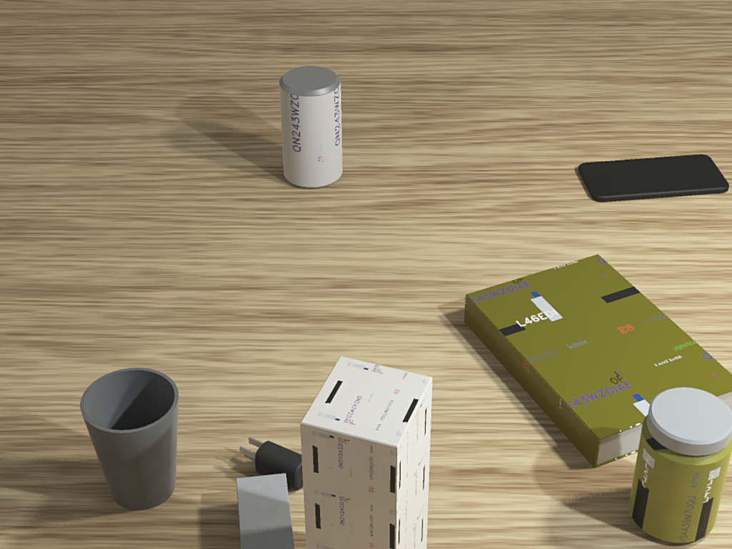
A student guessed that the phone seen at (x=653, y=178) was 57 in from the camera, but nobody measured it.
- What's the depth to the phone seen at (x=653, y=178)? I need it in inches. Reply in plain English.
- It's about 54.2 in away.
